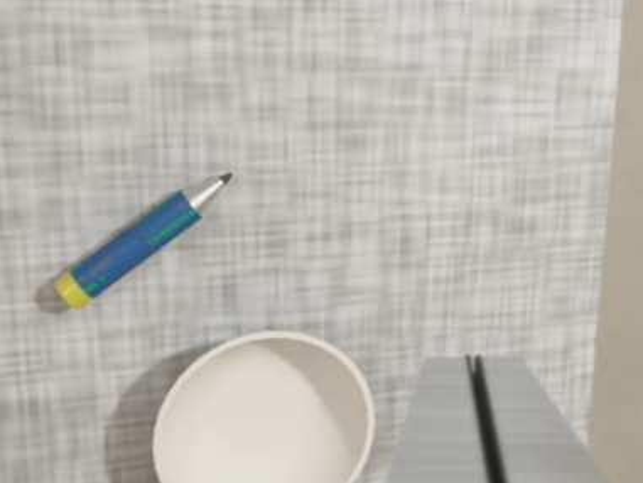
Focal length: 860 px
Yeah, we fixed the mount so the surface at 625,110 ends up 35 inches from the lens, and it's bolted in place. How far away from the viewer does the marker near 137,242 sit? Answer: 11.7 inches.
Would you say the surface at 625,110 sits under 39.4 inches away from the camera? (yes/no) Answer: Yes.
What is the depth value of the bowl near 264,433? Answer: 13.2 inches.
